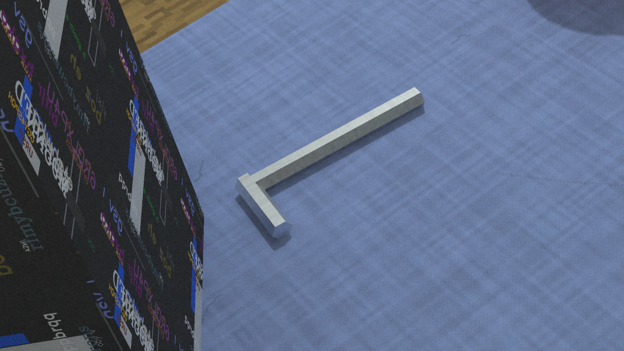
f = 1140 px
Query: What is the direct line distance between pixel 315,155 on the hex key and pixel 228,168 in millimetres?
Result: around 30 millimetres
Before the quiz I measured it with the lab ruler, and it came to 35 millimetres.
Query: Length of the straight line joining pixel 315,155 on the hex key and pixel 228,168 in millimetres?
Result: 35 millimetres
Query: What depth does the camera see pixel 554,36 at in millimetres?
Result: around 440 millimetres
